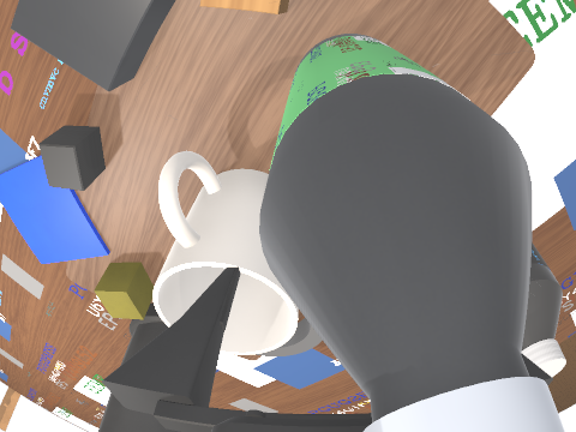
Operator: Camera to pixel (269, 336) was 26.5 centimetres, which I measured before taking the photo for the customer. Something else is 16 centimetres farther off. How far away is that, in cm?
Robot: That would be 42.5 centimetres.
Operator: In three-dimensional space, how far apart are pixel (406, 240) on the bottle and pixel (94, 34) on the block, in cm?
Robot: Straight line: 24.9 centimetres.
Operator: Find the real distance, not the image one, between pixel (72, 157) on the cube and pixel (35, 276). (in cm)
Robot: 30.9 centimetres
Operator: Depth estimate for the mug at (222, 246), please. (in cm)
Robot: The camera is 21.6 centimetres from the mug at (222, 246).
